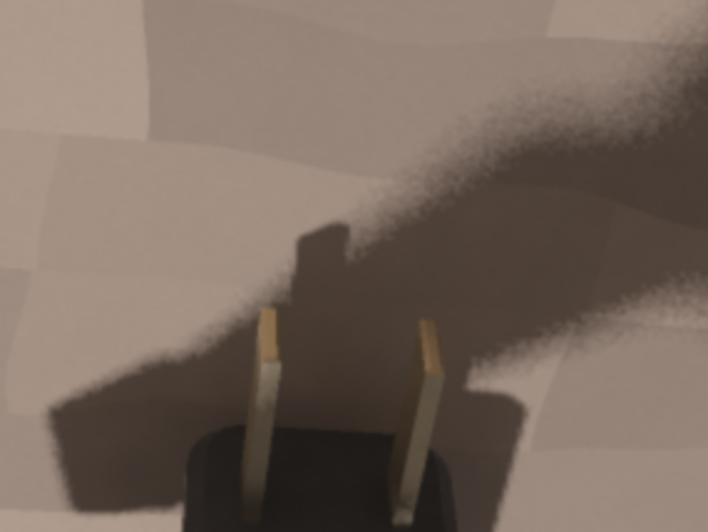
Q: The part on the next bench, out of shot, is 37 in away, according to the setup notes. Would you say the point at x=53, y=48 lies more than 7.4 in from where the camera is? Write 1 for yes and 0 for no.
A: 0
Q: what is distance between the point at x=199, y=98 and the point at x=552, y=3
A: 1.1 in
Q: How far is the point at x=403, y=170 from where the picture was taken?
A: 5.1 in
